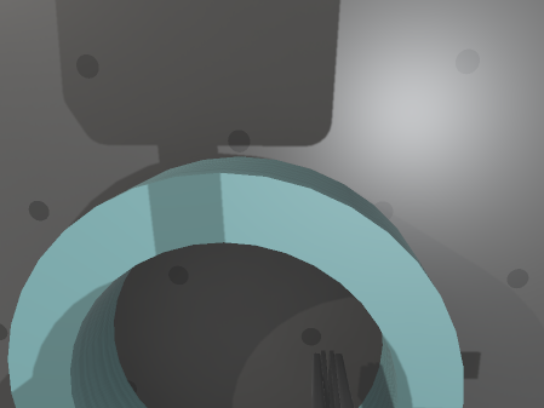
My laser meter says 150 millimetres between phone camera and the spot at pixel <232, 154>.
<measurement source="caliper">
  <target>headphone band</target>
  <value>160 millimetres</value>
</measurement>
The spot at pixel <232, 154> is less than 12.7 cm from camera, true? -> No.
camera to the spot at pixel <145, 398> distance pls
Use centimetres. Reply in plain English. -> 17.5 cm from the camera.
